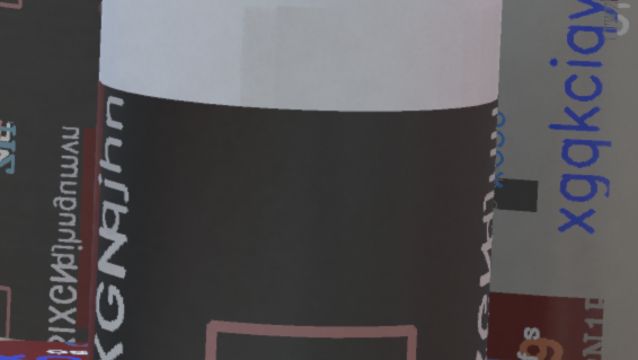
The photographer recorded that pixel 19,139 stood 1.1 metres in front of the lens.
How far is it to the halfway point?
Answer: 0.55 metres
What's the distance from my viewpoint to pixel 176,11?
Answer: ~0.87 metres
